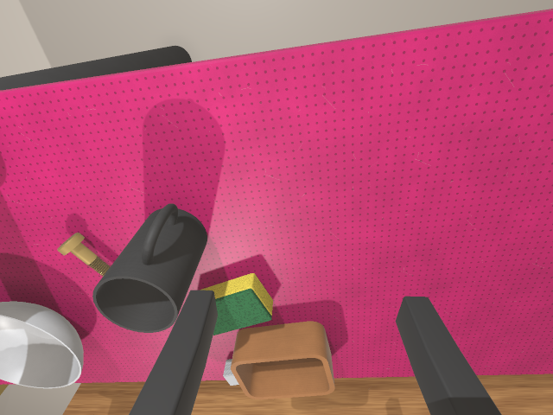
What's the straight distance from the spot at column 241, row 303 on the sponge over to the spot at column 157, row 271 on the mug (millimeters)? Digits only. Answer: 146
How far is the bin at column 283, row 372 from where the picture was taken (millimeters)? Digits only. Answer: 497
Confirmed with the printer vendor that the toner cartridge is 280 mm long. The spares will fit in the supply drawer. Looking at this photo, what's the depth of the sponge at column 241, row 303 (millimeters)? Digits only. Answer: 385
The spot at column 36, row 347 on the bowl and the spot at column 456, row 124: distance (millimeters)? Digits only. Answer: 703
